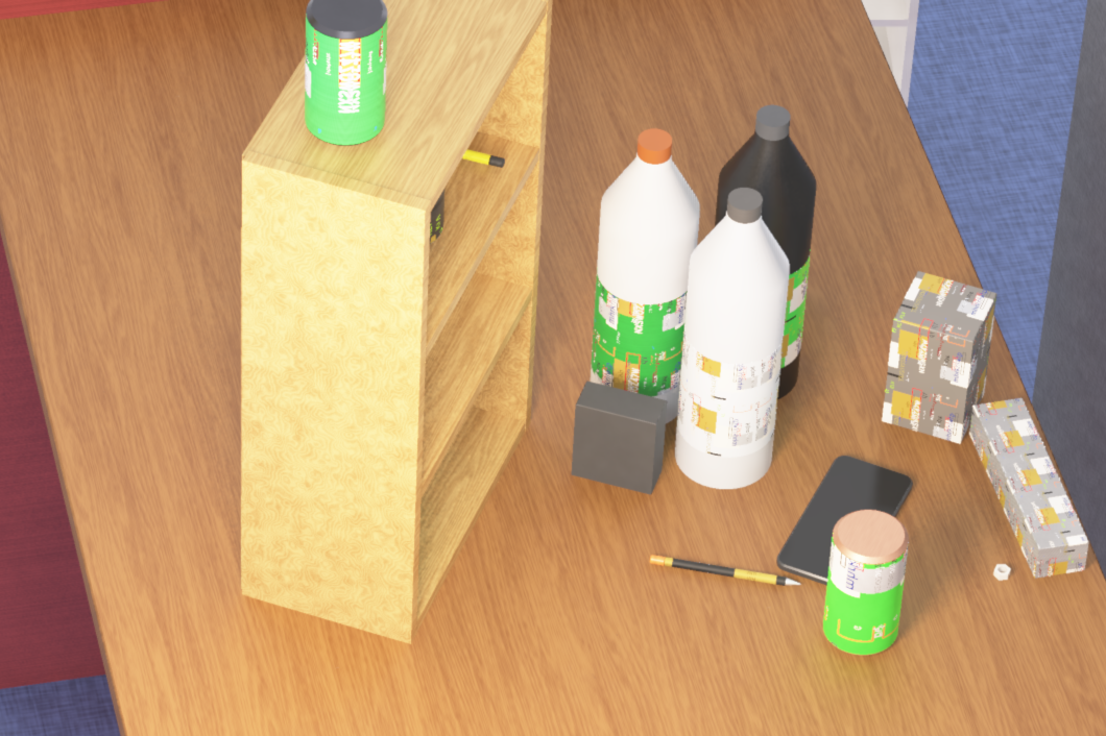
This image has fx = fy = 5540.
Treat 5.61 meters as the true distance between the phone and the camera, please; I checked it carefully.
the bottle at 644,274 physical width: 0.09 meters.
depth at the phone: 5.61 meters.
